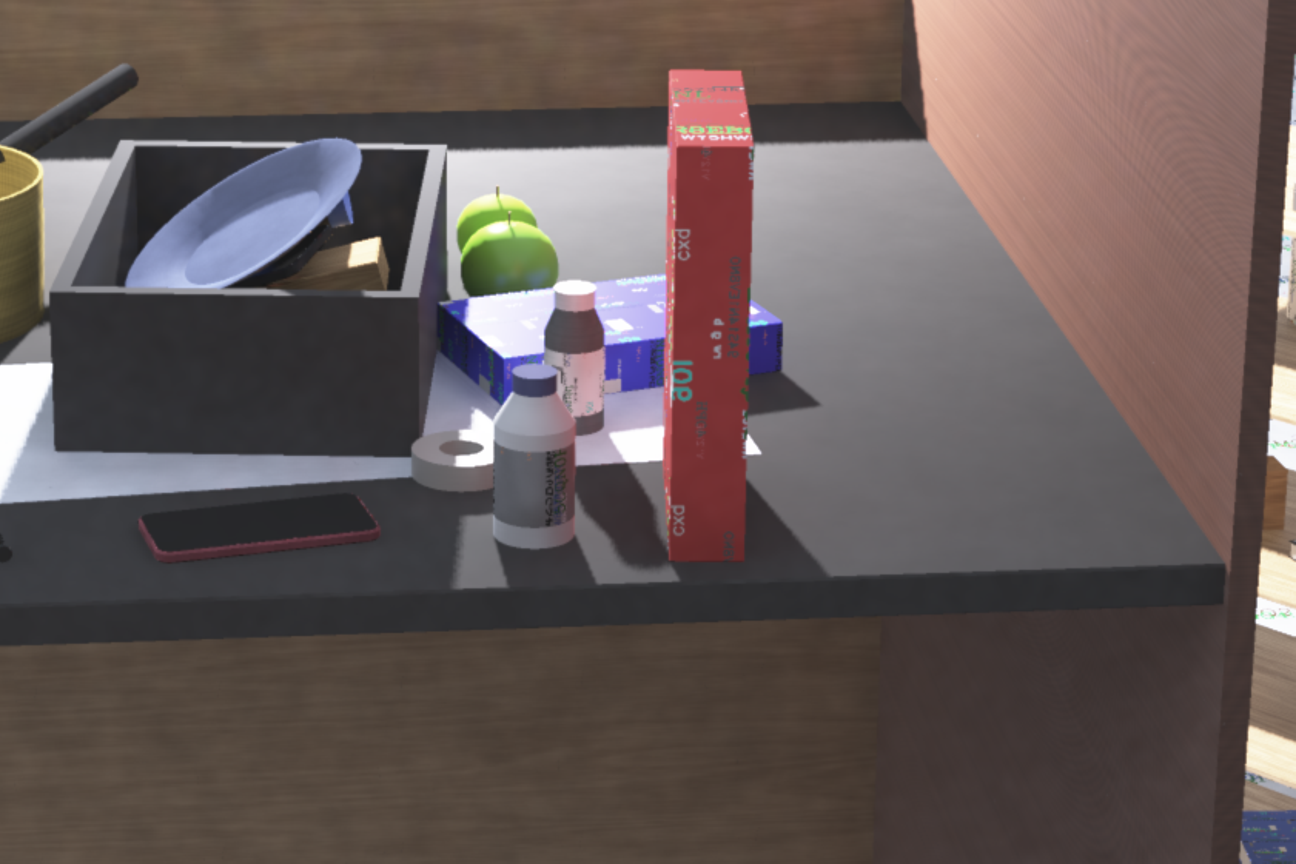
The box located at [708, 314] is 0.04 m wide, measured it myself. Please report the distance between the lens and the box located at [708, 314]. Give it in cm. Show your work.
Real size: about 4.0 cm (as stated)
Edges: (666, 315), (749, 317)
Size in the image = sqrt((749 - 666)^2 + (317 - 315)^2) = 83 px
Focal length: about 3890 px
Distance = focal length * real size / size in the image = 3890 * 4.0 / 83 = 187.5 cm
